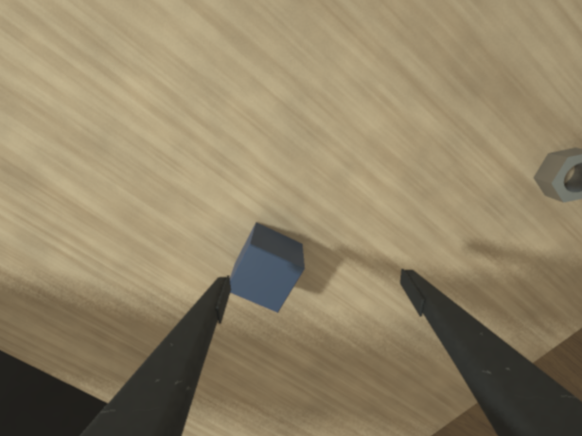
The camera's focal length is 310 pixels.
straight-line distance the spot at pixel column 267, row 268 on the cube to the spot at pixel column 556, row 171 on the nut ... 8.1 inches
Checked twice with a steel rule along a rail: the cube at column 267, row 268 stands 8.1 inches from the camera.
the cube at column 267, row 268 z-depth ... 8.1 inches
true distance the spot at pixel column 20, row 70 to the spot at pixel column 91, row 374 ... 10.2 inches
